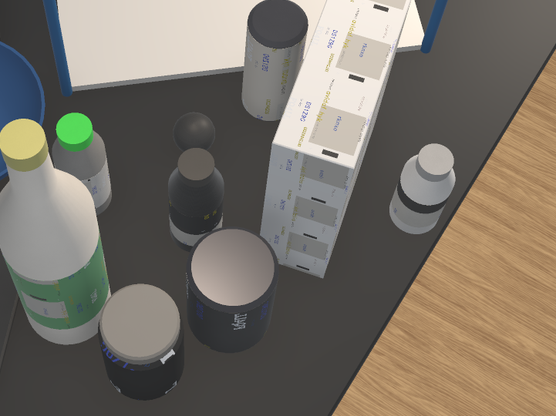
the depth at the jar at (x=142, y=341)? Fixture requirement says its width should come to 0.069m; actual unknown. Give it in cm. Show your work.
Actual span ≈ 6.6 cm
Endpoints: (99, 342), (183, 342)
Apparent span = 183 − 99 = 84 px
Focal length ≈ 1100 px
Distance from the camera = focal length × actual span / apparent span = 1100 × 6.6 / 84 = 86.4 cm
